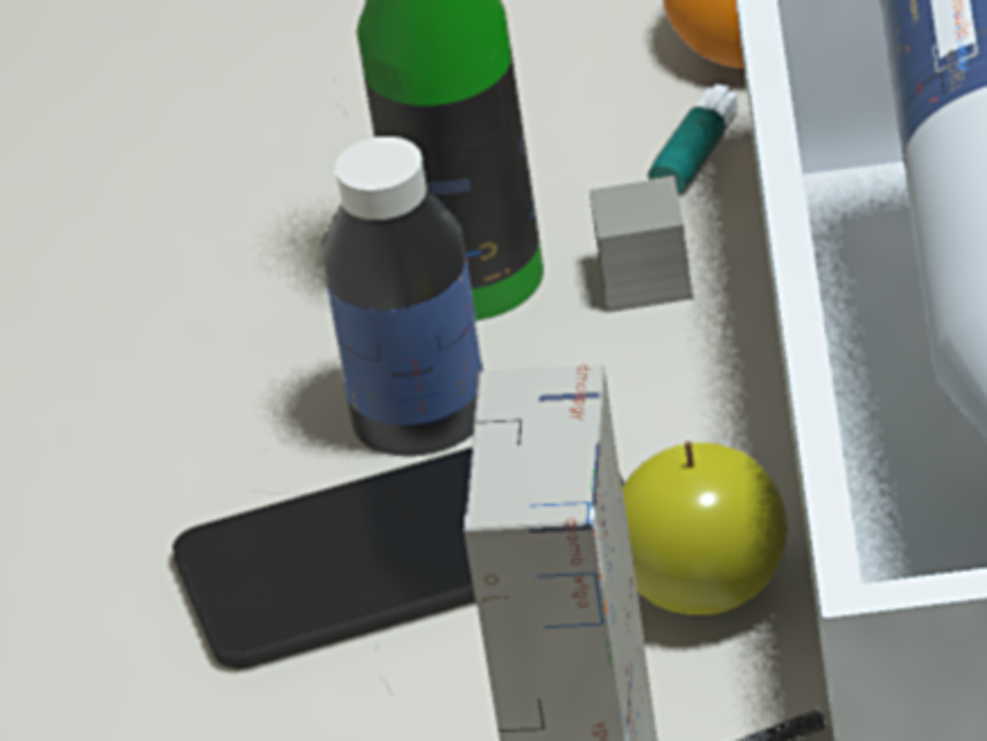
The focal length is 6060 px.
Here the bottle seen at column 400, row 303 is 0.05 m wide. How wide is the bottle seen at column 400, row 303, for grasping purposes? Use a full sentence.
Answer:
Width-wise, the bottle seen at column 400, row 303 comes in at 0.05 m.
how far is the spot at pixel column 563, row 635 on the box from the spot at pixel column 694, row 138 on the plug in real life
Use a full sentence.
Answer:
Measured point to point, the spot at pixel column 694, row 138 on the plug and the spot at pixel column 563, row 635 on the box are 0.42 m apart.
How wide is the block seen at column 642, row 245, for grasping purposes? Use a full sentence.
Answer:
The true width of the block seen at column 642, row 245 is 0.03 m.
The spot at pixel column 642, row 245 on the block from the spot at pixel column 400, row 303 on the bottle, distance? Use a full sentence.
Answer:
As the crow flies, the spot at pixel column 642, row 245 on the block to the spot at pixel column 400, row 303 on the bottle is 0.12 m.
